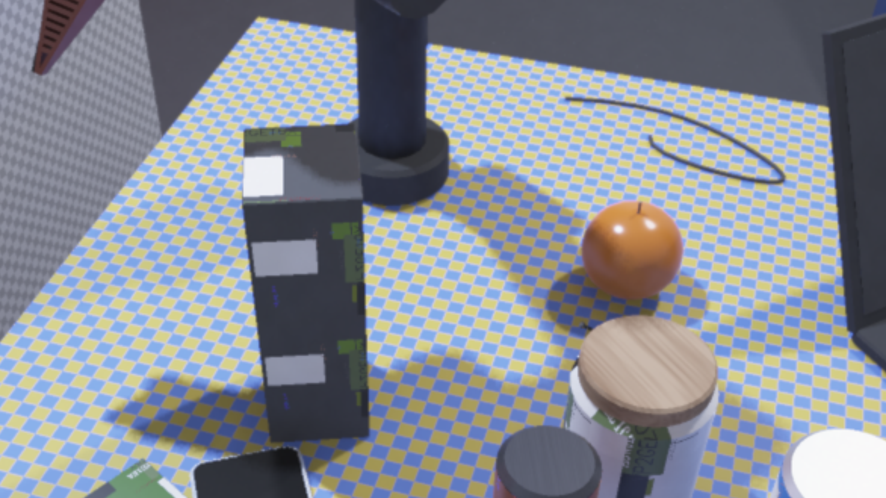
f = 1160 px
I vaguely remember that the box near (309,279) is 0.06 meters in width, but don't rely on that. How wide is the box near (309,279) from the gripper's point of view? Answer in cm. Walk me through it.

Depth ≈ 66.6 cm
Endpoints: (252, 285), (365, 280)
Apparent size = √((365 - 252)² + (285 - 280)²) = 113 px
Real size = depth · apparent size / focal length = 66.6 · 113 / 1160 = 6.5 cm
